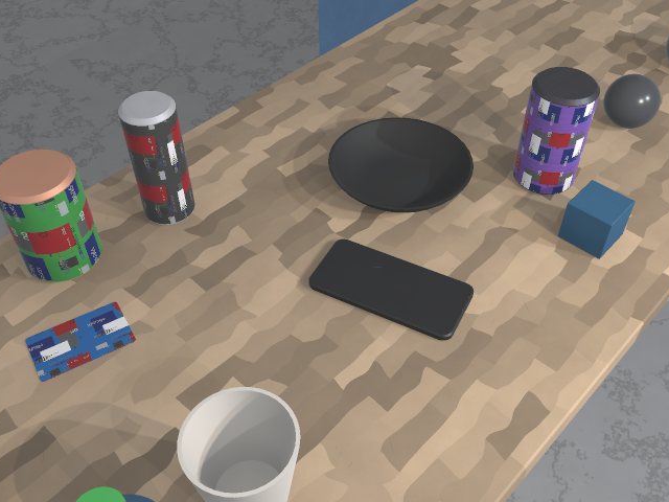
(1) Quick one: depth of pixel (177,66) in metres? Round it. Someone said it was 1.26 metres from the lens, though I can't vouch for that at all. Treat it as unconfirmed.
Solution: 2.68 metres
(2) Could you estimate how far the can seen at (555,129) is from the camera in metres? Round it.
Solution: 0.73 metres
